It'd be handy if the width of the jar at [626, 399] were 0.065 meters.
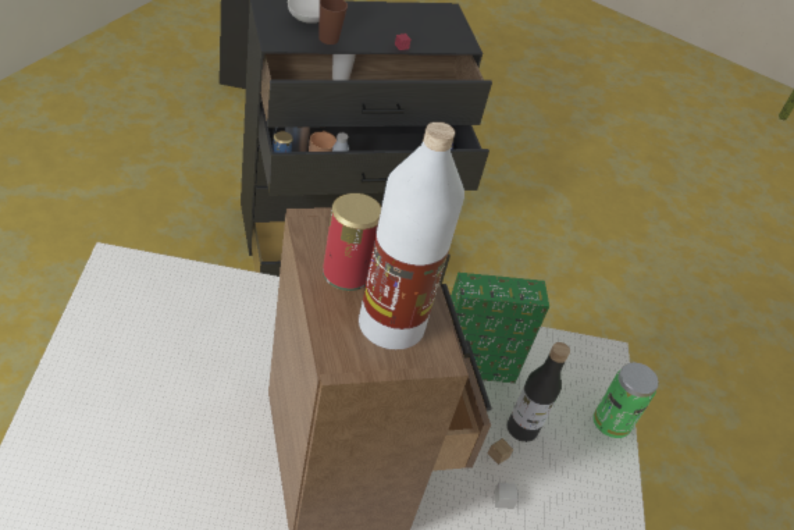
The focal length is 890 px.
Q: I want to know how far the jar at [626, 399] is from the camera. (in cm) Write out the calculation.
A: Actual span ~ 7.1 cm
Endpoints: (608, 388), (643, 411)
Span in pixels = sqrt((643 - 608)**2 + (411 - 388)**2) = 42 px
Depth = focal length * actual span / span in pixels = 890 * 7.1 / 42 = 150.5 cm
